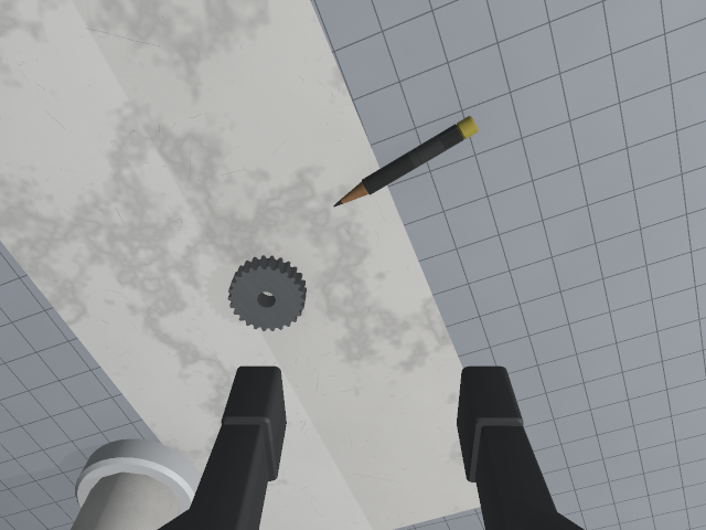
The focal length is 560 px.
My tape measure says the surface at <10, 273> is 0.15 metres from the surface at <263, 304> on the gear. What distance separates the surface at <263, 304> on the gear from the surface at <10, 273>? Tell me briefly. It comes to 0.15 metres.
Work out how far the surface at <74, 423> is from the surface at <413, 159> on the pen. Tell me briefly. It comes to 0.293 metres.
